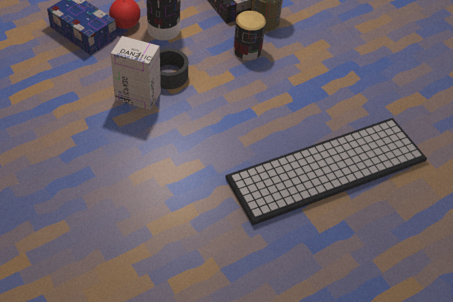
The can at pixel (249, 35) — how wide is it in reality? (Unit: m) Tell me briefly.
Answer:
Around 0.07 m, I'd say.
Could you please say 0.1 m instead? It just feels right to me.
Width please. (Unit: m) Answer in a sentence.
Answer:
I'd estimate 0.07 m.
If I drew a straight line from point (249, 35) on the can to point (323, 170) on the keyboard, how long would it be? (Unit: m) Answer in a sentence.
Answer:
I'd say 0.39 m.
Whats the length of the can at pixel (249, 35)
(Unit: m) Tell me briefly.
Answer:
Roughly 0.13 m at its longest.
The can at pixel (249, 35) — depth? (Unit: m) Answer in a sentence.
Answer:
It's 1.59 m away.
